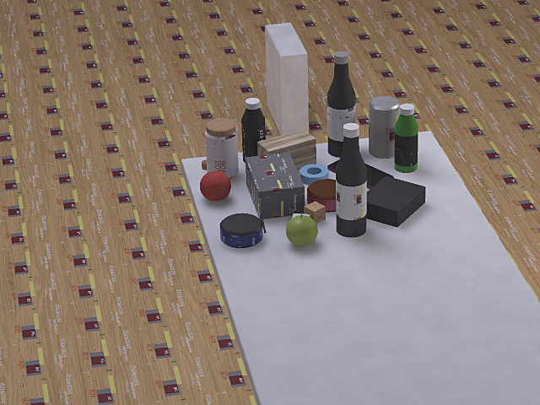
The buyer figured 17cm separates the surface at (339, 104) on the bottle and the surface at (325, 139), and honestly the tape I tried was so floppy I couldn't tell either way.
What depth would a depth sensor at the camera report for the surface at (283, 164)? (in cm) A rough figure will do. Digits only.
333
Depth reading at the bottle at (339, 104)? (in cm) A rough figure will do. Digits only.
343
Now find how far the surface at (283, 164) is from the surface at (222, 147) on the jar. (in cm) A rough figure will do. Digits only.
14
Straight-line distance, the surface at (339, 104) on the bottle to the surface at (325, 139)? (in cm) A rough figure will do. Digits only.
157
